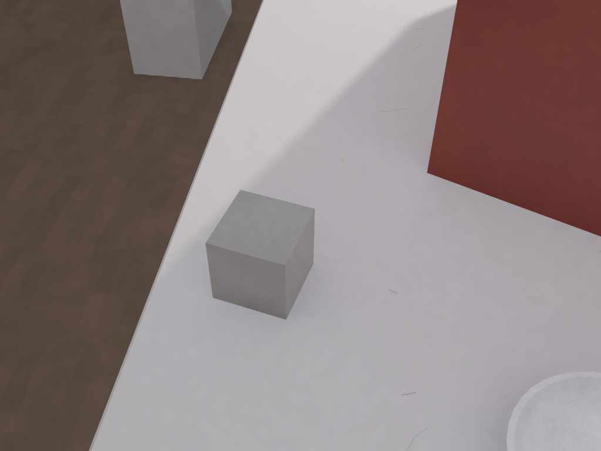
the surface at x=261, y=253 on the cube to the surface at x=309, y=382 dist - 66 mm
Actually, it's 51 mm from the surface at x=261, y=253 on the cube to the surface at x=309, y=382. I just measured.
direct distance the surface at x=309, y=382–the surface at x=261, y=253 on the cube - 51 mm
